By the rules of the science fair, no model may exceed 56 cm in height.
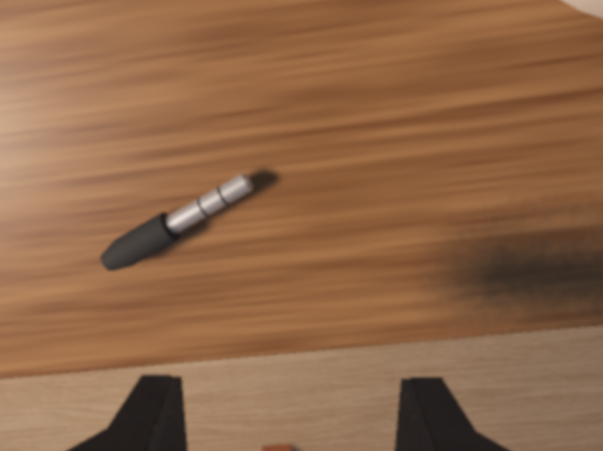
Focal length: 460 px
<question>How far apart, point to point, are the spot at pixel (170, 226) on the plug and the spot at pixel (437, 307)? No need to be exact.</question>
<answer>About 9 cm.</answer>
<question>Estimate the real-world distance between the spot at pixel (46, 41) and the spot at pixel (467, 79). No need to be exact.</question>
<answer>About 13 cm.</answer>
